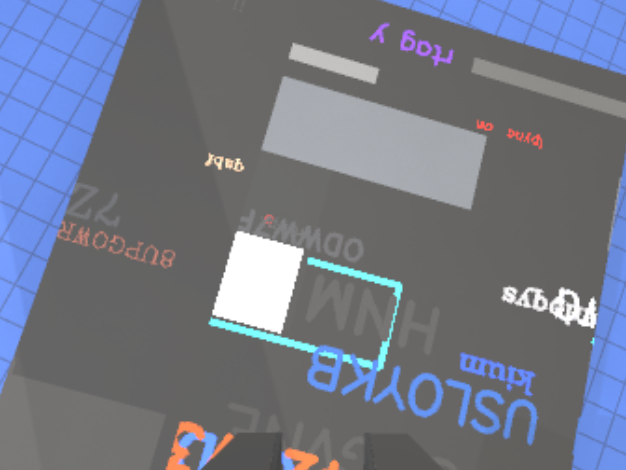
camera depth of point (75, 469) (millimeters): 192
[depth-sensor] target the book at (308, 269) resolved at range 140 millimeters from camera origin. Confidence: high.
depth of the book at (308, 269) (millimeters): 140
